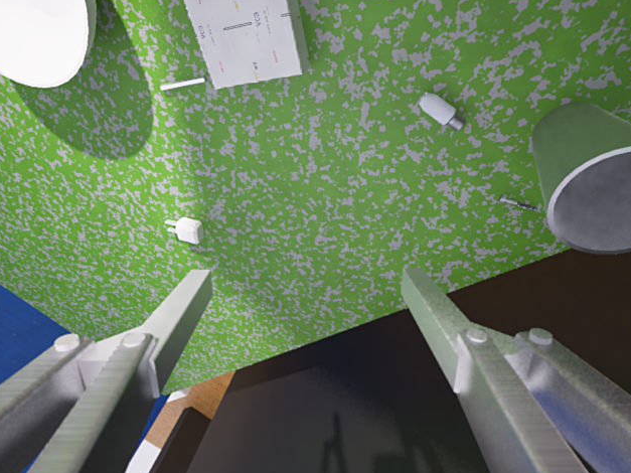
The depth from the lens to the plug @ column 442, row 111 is 289 mm.
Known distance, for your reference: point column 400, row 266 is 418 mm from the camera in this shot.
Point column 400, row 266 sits 418 mm from the camera.
